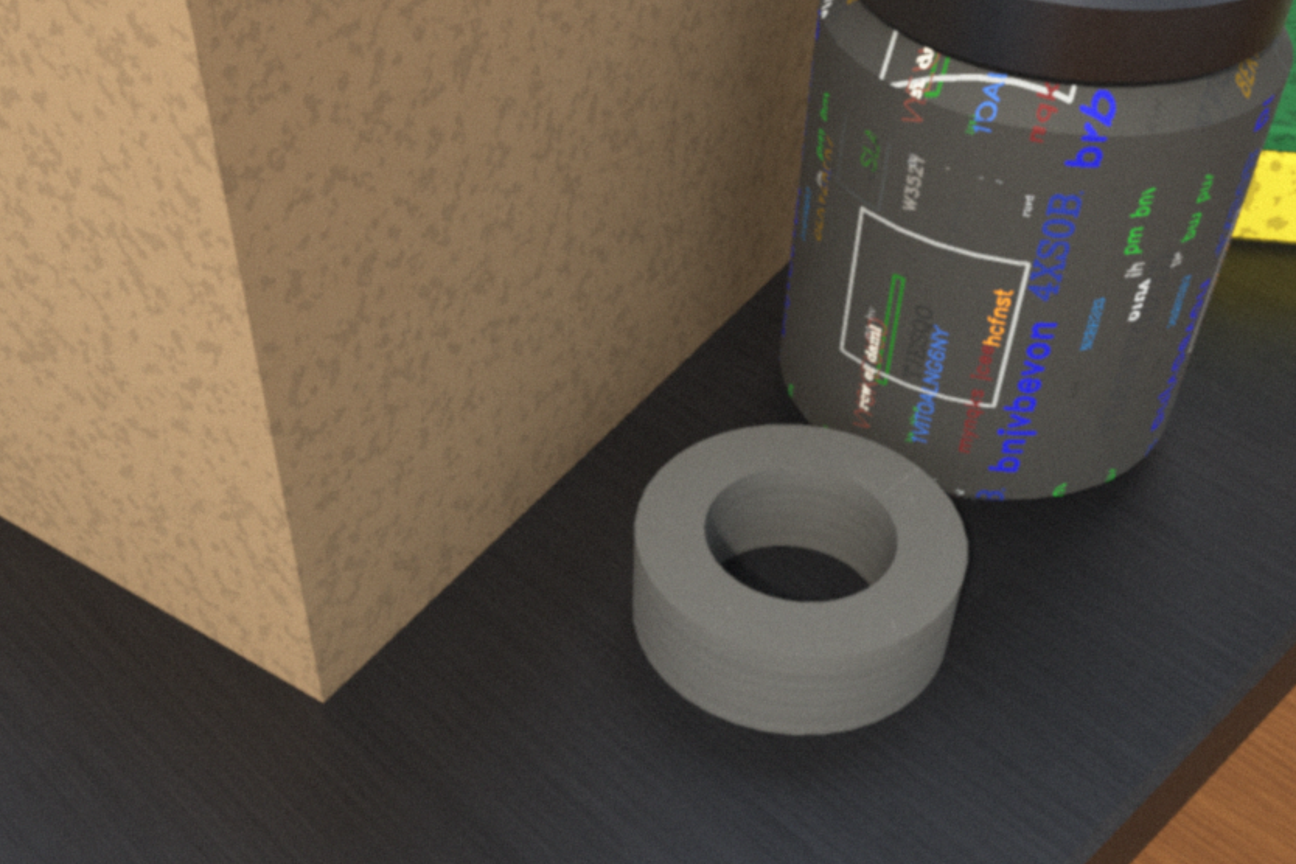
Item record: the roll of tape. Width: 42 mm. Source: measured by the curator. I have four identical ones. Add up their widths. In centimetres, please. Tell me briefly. That would be 16.8 cm.
